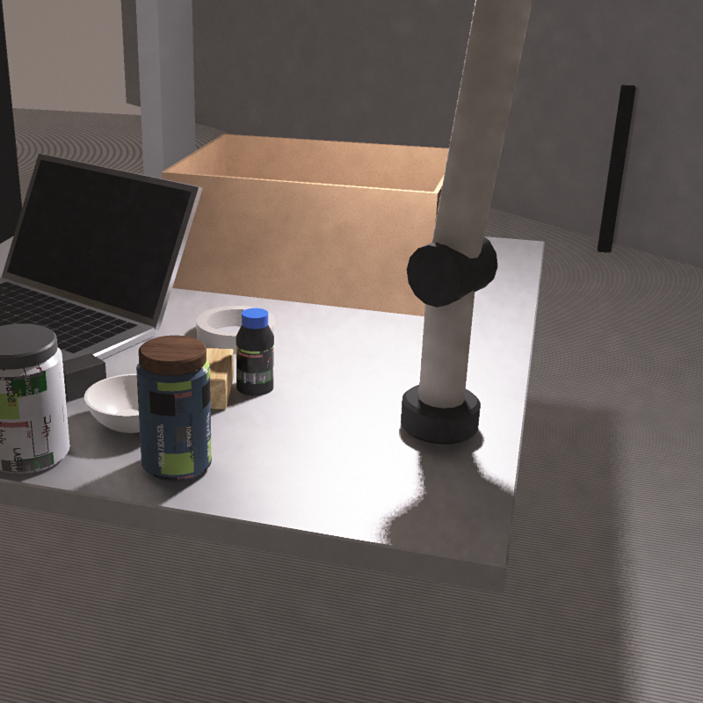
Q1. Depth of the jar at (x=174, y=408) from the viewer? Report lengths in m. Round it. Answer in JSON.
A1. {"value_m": 0.94}

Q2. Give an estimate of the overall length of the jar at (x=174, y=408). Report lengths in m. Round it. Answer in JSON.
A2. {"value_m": 0.14}

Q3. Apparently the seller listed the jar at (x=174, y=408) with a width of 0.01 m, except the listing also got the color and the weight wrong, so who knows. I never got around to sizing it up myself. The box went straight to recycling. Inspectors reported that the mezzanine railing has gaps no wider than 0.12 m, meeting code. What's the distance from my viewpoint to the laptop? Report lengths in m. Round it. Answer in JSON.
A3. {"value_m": 1.39}

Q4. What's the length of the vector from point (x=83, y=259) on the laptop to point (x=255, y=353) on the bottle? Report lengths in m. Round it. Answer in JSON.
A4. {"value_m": 0.38}

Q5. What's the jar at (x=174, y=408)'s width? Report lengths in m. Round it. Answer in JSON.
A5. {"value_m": 0.07}

